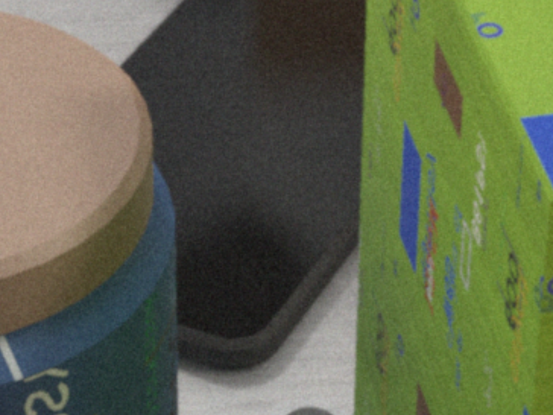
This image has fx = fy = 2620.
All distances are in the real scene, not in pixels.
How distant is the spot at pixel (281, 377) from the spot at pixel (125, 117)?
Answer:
11.8 cm.
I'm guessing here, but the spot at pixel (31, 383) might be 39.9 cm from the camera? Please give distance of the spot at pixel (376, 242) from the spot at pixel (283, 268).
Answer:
11.3 cm.
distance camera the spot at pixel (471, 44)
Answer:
35.5 cm.
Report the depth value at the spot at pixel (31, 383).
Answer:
40.9 cm.
